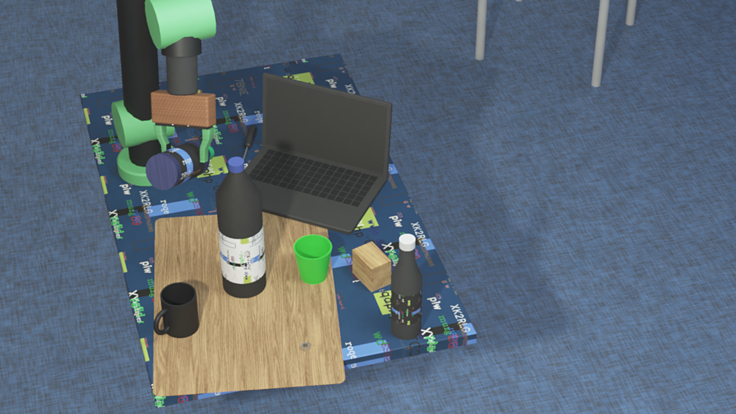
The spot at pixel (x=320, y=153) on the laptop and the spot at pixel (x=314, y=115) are 0.3 ft apart.
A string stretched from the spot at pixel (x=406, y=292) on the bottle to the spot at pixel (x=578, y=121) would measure 6.1 ft.
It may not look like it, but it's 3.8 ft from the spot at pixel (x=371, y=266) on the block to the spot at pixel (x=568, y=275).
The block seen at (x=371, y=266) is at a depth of 10.3 ft.
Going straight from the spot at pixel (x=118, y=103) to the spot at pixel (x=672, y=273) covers 5.3 ft.
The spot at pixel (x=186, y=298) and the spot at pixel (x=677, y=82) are 7.5 ft apart.
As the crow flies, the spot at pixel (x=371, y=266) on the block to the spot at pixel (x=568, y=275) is 3.8 ft.
